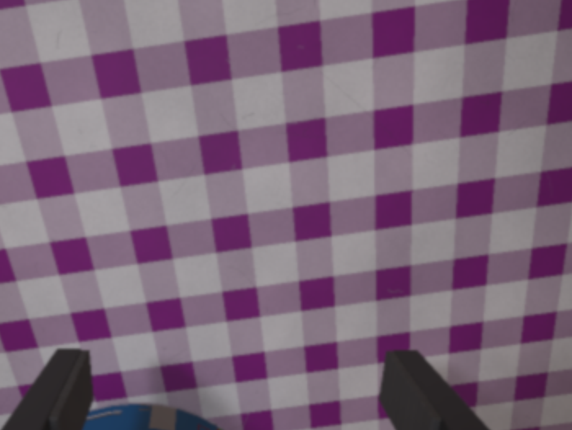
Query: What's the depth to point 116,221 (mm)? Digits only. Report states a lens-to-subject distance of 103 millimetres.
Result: 103
